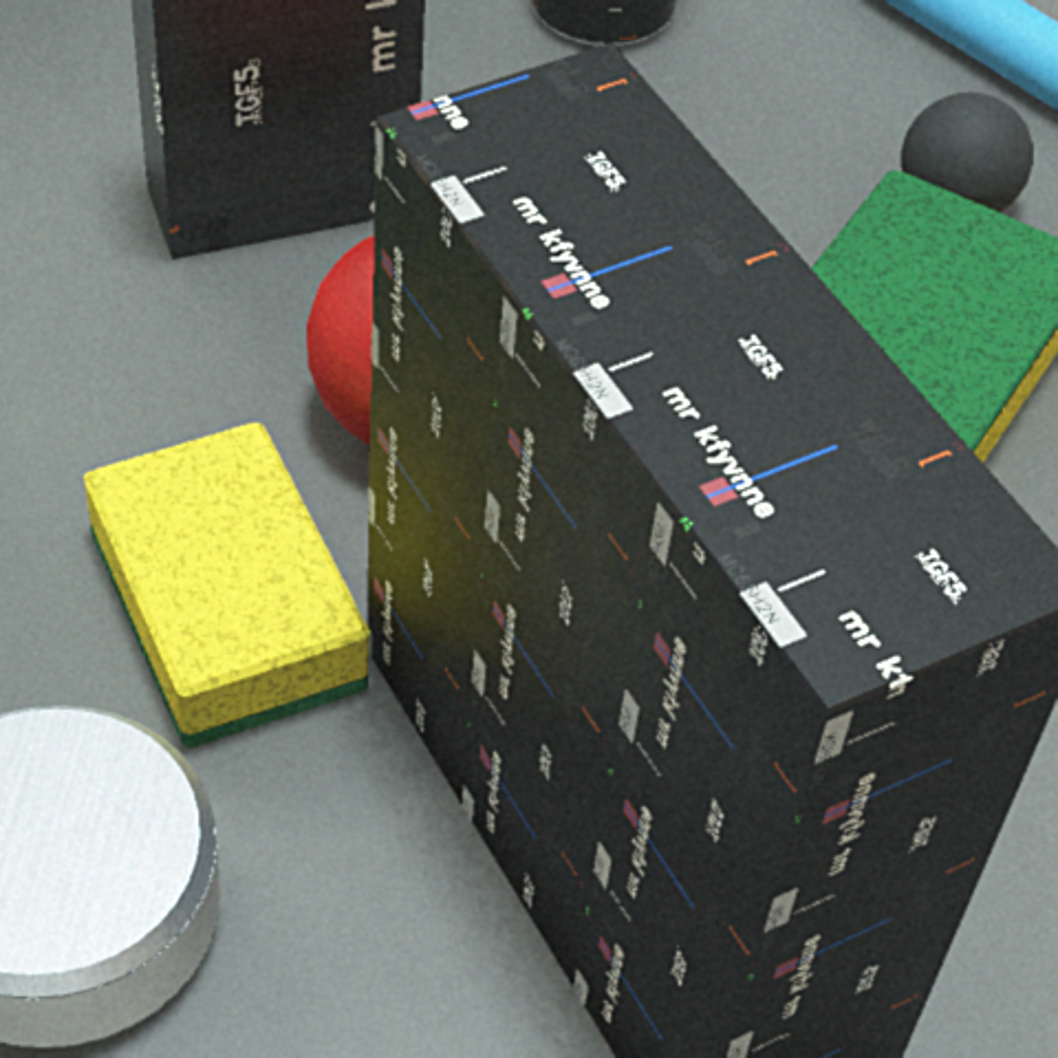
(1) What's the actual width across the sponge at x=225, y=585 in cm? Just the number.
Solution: 5.8
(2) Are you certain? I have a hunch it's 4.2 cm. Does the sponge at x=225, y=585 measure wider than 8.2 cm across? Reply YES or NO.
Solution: NO.
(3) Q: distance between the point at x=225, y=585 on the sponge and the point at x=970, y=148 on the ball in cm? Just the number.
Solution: 29.1
